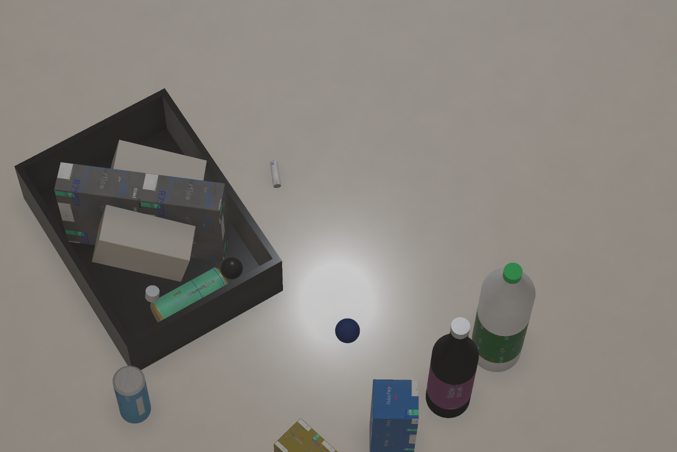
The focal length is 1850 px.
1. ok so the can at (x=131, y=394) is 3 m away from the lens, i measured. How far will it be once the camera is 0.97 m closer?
2.03 m
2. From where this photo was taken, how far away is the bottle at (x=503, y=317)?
2.97 m
